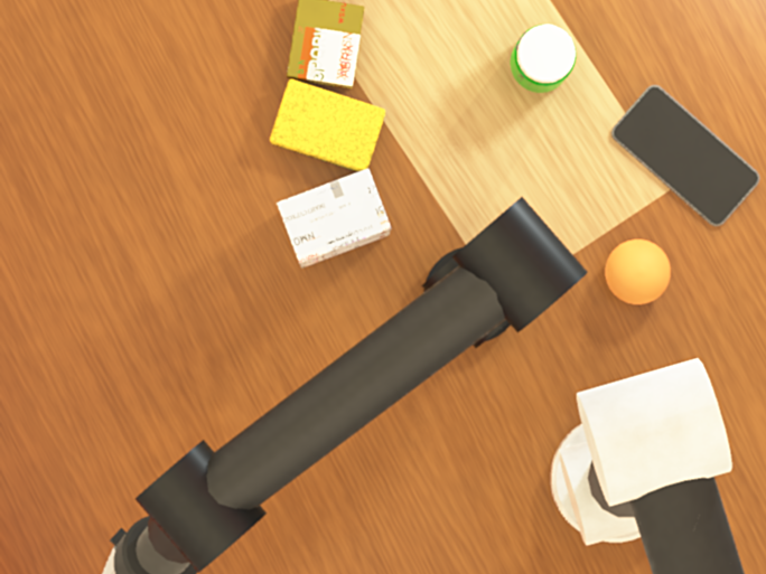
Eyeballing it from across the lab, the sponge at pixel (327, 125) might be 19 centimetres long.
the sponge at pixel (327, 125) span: 10 centimetres
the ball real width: 7 centimetres
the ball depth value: 317 centimetres
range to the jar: 314 centimetres
